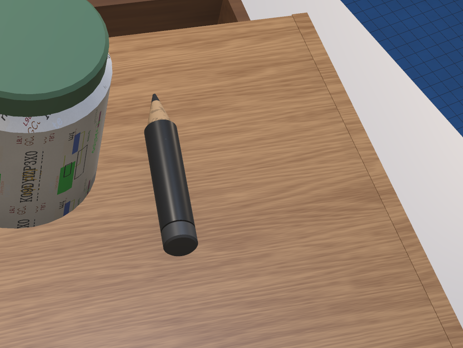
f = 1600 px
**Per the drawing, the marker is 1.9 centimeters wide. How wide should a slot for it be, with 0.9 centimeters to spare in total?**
It works out to 2.8 centimeters.

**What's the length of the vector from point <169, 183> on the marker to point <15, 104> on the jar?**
Straight-line distance, point <169, 183> on the marker to point <15, 104> on the jar: 12.6 centimeters.

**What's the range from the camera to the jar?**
The jar sits 80.7 centimeters from the camera.

